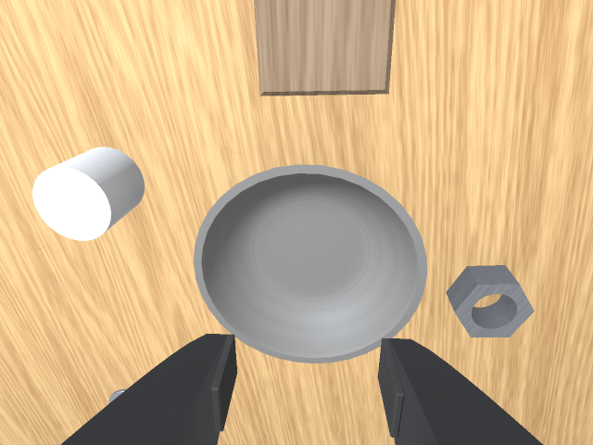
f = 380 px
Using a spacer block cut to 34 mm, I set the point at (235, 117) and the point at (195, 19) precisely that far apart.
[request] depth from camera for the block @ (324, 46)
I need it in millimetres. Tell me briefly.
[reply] 97 mm.
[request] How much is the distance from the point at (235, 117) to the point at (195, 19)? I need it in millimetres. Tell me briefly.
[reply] 34 mm
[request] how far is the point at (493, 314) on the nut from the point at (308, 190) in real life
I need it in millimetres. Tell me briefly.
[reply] 95 mm
